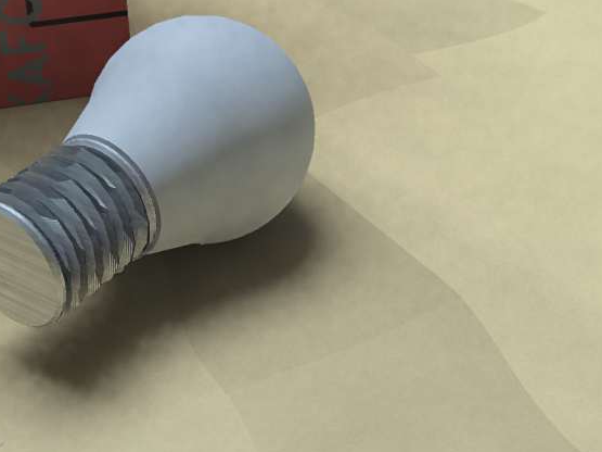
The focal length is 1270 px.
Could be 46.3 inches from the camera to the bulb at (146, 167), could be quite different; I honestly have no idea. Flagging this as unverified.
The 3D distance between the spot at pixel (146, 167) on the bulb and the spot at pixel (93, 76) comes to 3.6 inches.
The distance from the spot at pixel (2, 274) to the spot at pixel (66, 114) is 3.7 inches.
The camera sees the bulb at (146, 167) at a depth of 9 inches.
